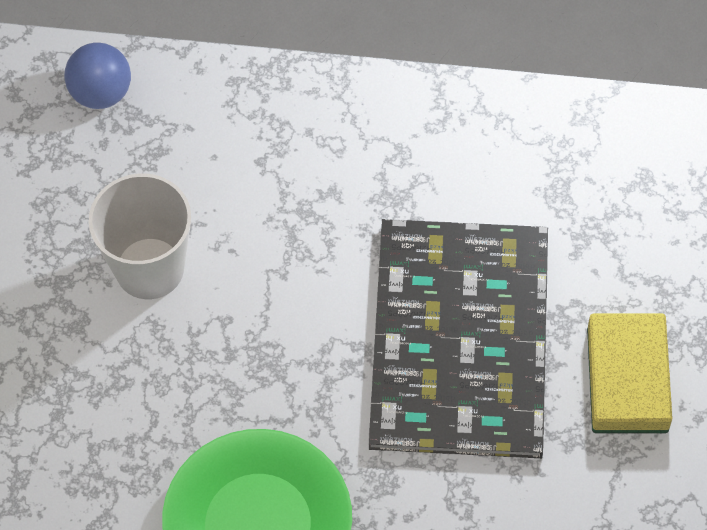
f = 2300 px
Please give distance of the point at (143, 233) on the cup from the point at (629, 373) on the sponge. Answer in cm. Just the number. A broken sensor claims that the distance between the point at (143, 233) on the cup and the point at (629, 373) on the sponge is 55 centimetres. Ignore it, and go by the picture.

42

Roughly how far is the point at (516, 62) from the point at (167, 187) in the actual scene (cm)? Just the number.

116

